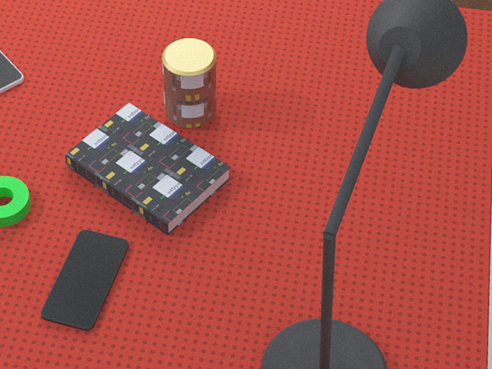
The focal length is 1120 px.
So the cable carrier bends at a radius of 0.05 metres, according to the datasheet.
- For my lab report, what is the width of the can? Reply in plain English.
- Around 0.07 metres across.
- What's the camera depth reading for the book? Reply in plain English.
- It's 1.51 metres away.
